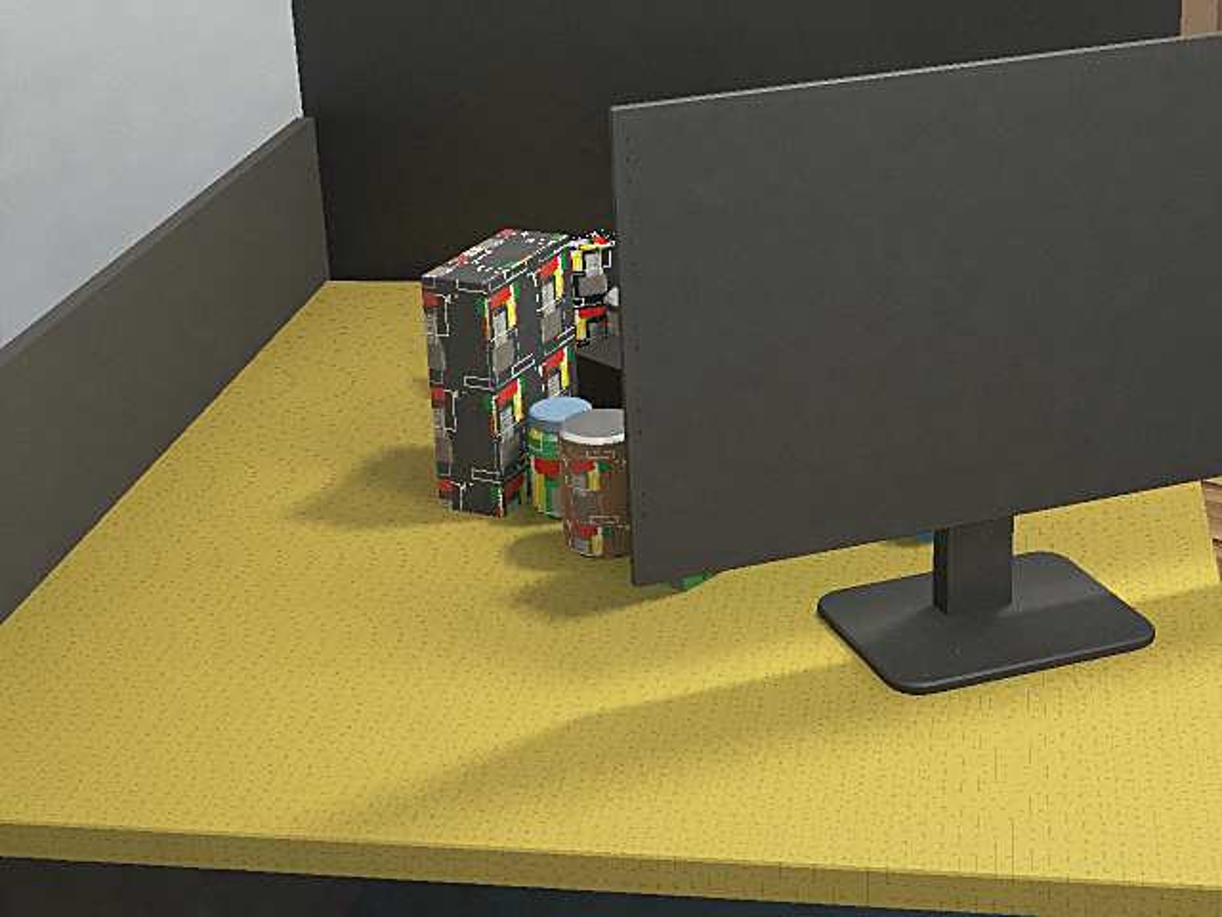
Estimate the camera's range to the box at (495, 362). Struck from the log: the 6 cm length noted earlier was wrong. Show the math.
Real size ≈ 24.3 cm
Endpoints: (493, 238), (509, 511)
Size in the image = √((509 − 493)² + (511 − 238)²) = 273 px
Focal length ≈ 2120 px
Distance from the camera = focal length × real size ÷ size in the image = 2120 × 24.3 ÷ 273 = 188.7 cm
